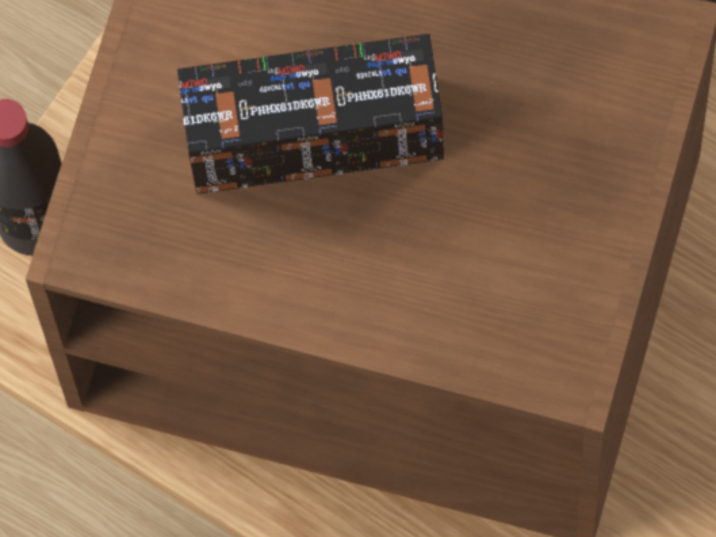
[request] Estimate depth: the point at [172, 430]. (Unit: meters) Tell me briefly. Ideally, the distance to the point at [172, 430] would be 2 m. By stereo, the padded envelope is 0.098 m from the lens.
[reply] The depth of the point at [172, 430] is 3.42 m.
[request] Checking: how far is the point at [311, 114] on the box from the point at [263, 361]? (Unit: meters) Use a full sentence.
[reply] As the crow flies, the point at [311, 114] on the box to the point at [263, 361] is 0.27 m.
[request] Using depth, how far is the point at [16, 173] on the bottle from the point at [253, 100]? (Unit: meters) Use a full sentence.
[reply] In the real scene, the point at [16, 173] on the bottle and the point at [253, 100] are separated by 0.31 m, point to point.
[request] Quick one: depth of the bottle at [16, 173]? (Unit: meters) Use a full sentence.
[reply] The range from the camera to the bottle at [16, 173] is 3.32 m.
